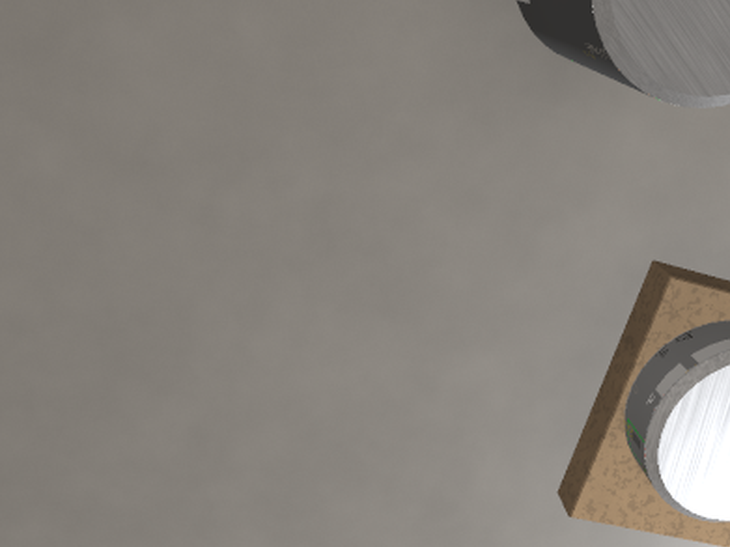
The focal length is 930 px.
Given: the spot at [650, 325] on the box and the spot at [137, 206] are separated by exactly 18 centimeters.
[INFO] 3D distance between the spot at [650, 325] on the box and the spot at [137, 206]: 18 centimeters
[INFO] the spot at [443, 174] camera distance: 32 centimeters
